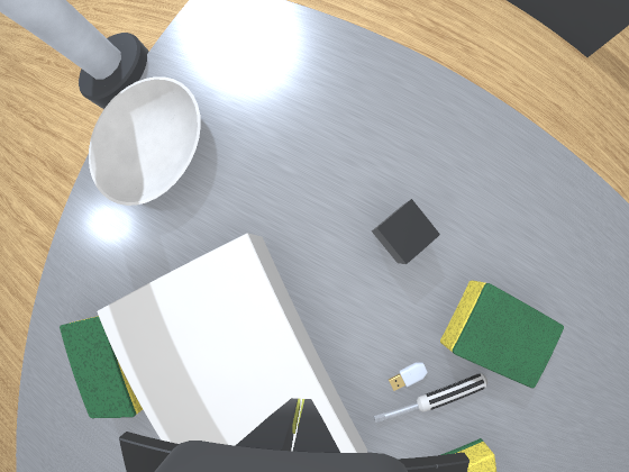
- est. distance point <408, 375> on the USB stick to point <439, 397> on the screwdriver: 1.4 inches
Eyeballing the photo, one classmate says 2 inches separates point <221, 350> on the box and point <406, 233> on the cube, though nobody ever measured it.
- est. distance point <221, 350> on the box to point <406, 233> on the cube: 6.5 inches
